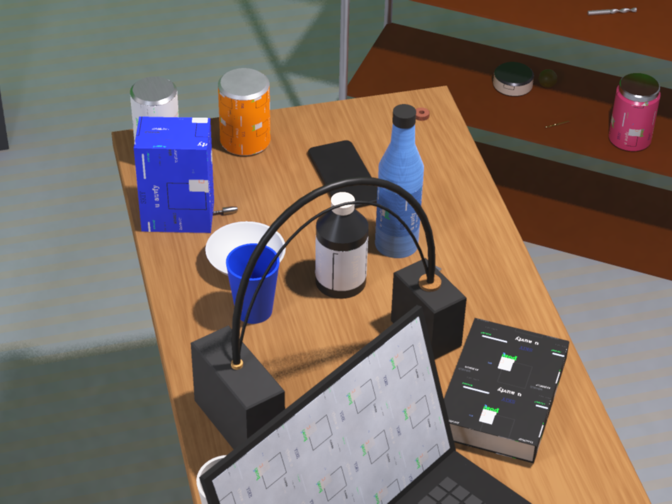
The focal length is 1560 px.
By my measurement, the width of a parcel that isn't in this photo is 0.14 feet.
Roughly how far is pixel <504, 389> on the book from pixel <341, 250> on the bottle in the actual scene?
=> 0.9 feet
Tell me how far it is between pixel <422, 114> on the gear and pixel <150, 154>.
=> 1.6 feet
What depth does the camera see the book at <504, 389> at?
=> 6.3 feet
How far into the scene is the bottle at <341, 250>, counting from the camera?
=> 6.6 feet
